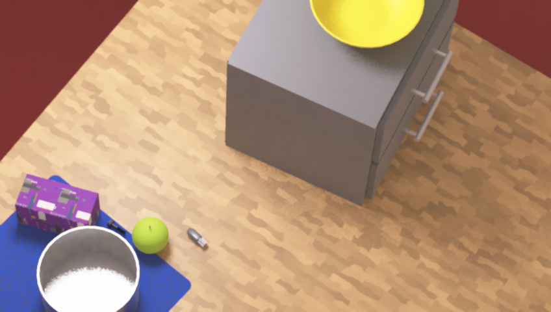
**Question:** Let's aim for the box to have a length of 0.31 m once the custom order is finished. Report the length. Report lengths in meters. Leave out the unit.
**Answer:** 0.14

